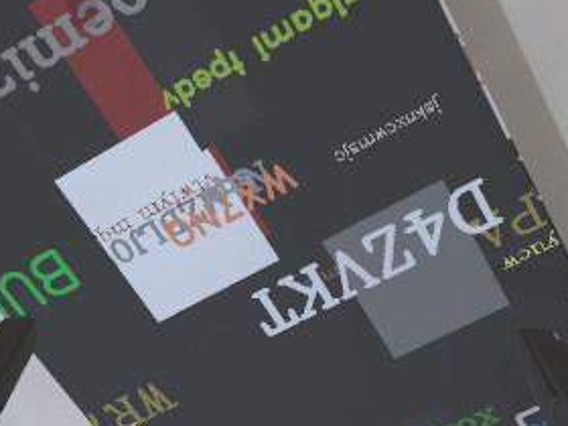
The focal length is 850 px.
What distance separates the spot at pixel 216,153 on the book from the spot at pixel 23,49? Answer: 5 cm
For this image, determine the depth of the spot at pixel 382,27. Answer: 19.3 cm
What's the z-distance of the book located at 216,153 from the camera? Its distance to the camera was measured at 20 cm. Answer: 20 cm
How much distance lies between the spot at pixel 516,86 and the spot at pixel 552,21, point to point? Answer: 1.8 cm
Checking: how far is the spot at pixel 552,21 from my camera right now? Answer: 22 cm
